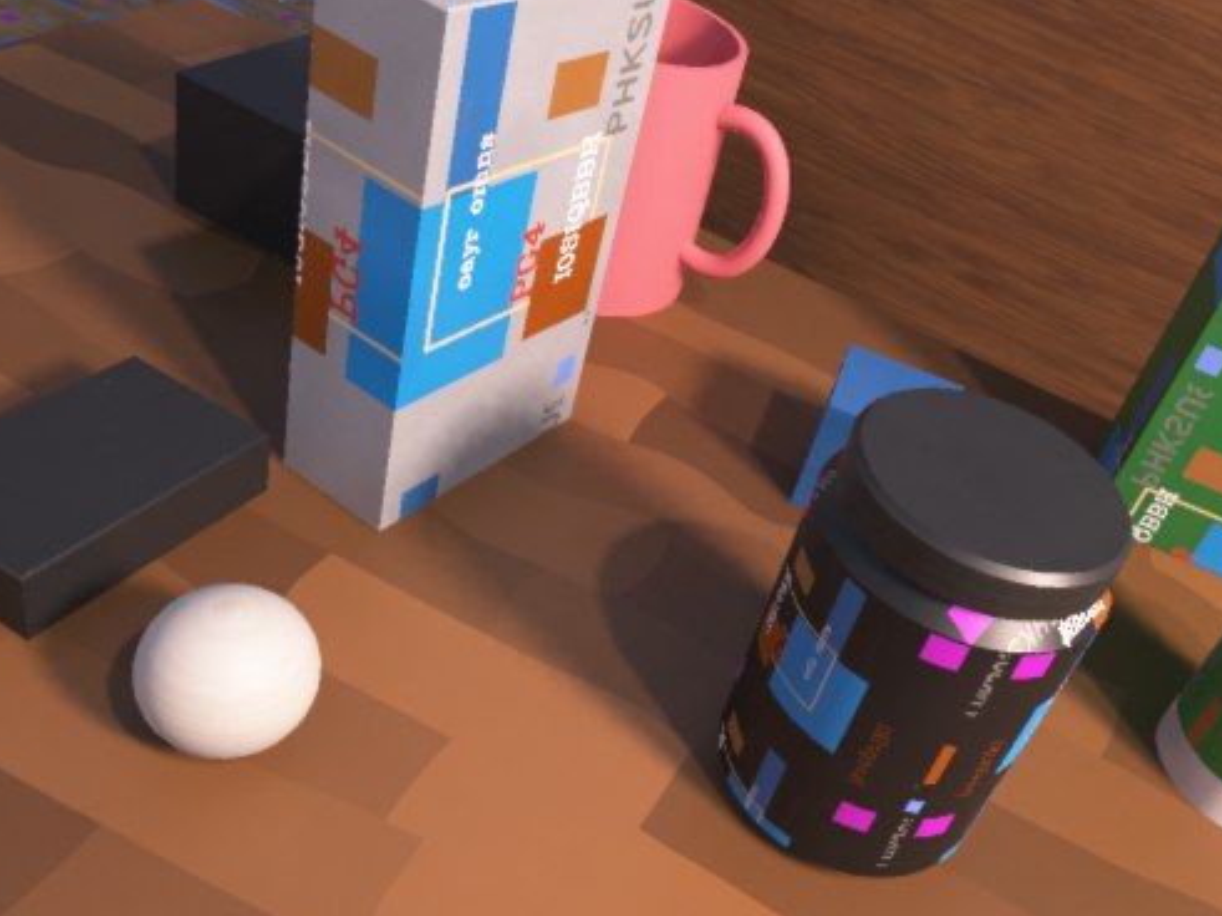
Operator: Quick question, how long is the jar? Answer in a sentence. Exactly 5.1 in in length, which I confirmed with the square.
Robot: The overall length of the jar works out to 5.1 in.
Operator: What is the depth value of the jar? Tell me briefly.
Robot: The depth of the jar is 11.1 in.
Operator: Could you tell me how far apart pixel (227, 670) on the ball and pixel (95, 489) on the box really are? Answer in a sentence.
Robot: As the crow flies, pixel (227, 670) on the ball to pixel (95, 489) on the box is 3.4 in.
